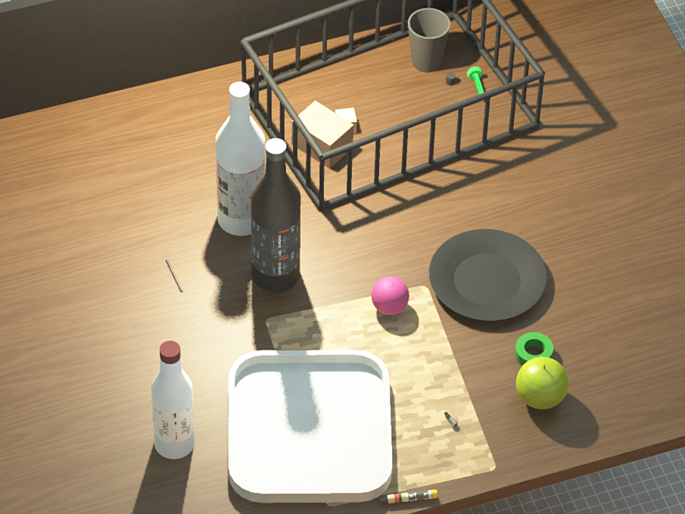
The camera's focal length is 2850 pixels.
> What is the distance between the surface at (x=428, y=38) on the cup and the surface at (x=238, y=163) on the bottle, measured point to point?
That's roughly 0.47 metres.
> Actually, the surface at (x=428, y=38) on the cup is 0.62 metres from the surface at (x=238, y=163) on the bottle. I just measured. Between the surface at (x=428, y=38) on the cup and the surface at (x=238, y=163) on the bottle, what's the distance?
It comes to 0.62 metres.
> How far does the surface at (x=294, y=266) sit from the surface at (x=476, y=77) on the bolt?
I get 0.7 metres.
